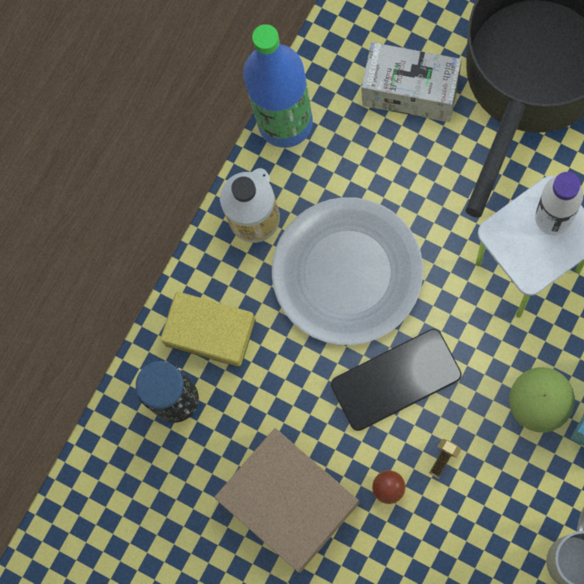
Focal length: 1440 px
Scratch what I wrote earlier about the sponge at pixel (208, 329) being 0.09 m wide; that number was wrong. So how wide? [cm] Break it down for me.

Depth ≈ 186.7 cm
Edges: (200, 355), (215, 302)
Size in pixels = √((215 − 200)² + (355 − 302)²) = 55 px
True size = depth × size in pixels ÷ focal length = 186.7 × 55 ÷ 1440 = 7.1 cm
